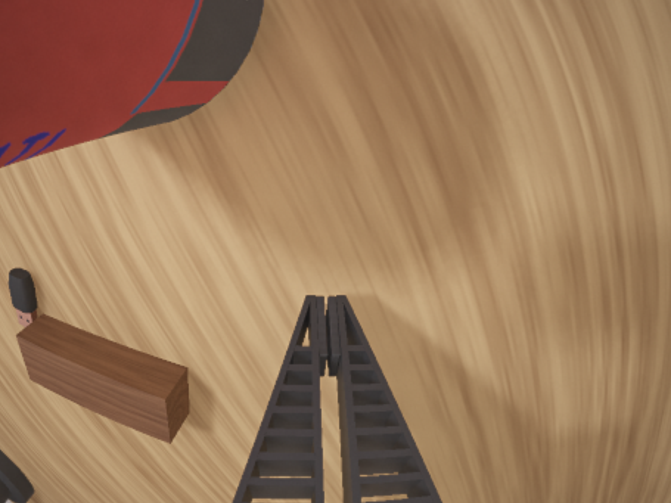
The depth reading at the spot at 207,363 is 14.7 centimetres.
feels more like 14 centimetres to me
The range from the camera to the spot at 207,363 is 14.7 centimetres.
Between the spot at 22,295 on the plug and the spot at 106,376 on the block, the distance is 6 centimetres.
